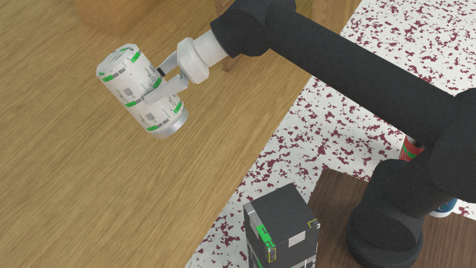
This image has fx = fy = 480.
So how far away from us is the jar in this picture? 737 mm
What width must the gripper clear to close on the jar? 75 mm
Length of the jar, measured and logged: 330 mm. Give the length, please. 330 mm
